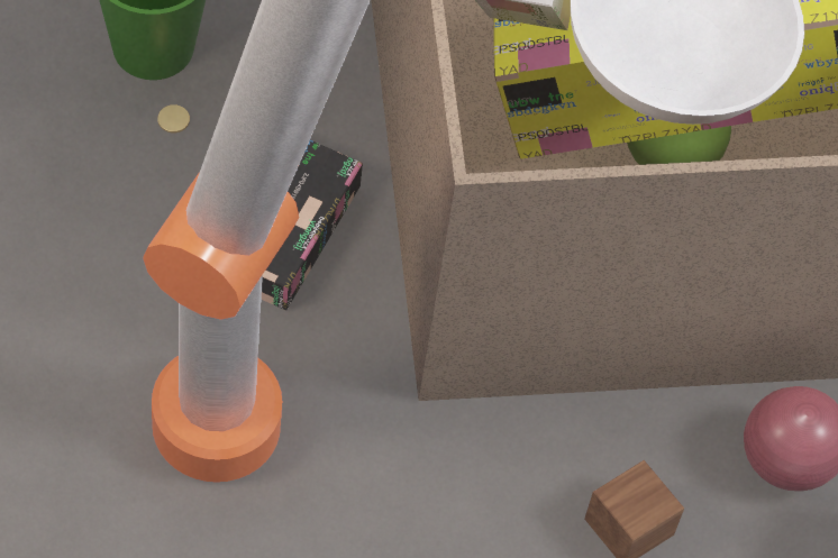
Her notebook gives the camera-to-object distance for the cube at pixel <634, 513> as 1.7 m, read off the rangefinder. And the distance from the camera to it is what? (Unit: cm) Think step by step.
Depth = 170.0 cm (your figure)
Answer: 170.0 cm
